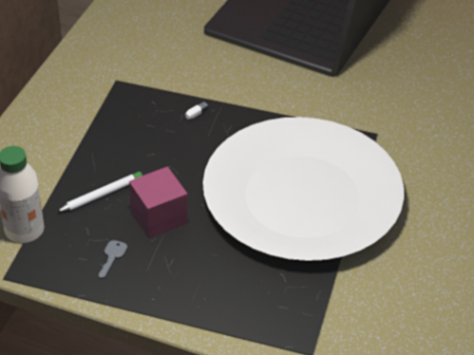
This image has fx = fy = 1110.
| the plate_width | 0.24 m. |
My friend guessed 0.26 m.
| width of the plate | 0.24 m. |
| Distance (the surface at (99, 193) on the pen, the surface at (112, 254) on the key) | 0.1 m. |
